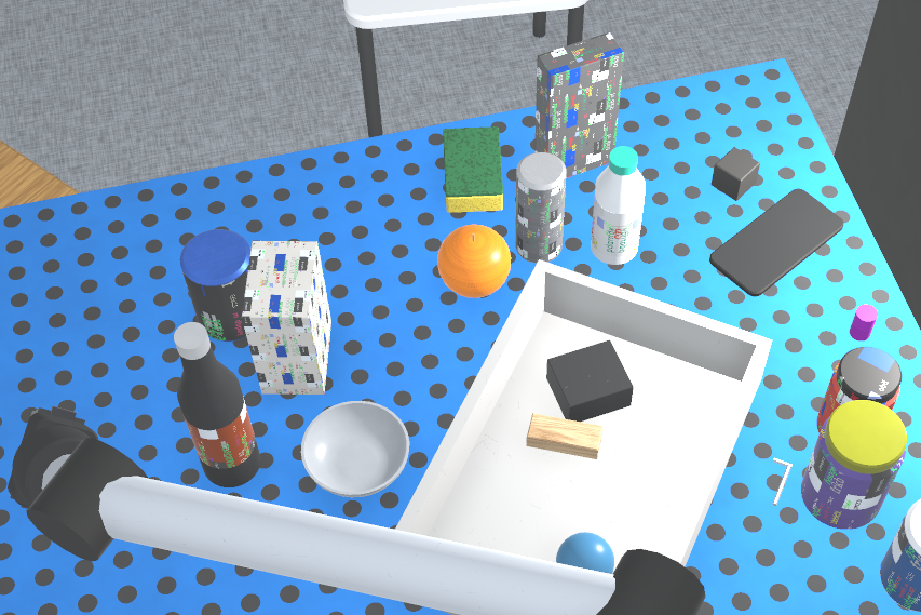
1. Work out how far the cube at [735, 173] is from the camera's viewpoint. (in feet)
5.4 ft
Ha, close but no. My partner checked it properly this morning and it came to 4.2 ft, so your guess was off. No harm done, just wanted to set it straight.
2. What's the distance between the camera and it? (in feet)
4.2 ft
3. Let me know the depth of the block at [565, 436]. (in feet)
3.8 ft
